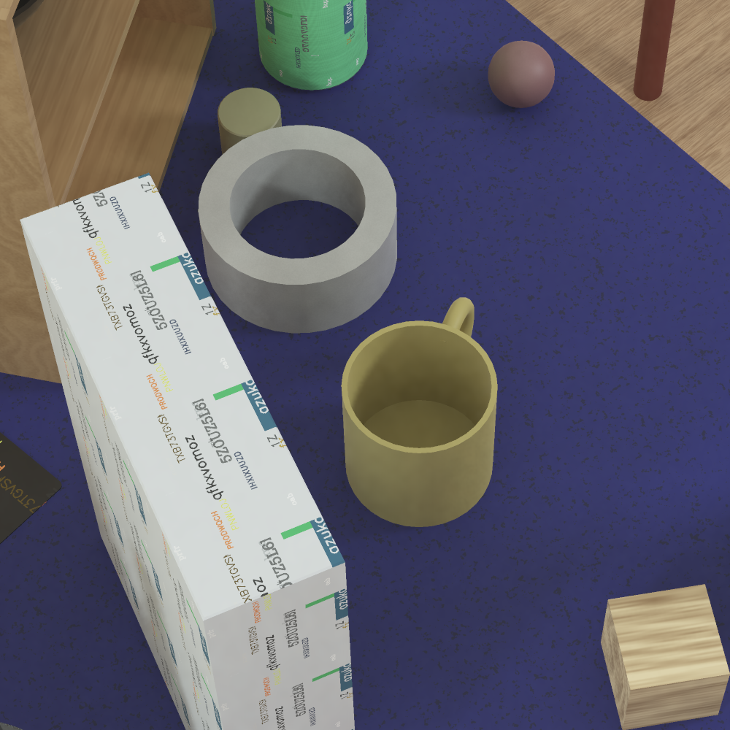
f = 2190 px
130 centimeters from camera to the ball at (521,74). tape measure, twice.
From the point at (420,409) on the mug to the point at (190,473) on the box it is 36.2 centimeters.
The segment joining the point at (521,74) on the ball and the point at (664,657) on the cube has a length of 38.9 centimeters.
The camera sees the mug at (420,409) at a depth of 121.4 centimeters.
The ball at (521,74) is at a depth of 130 centimeters.
